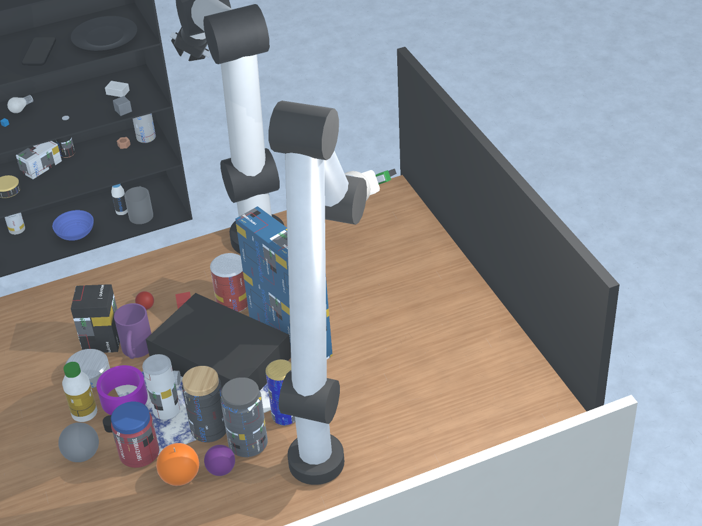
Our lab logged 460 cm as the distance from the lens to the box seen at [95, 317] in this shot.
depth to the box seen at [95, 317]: 460 cm
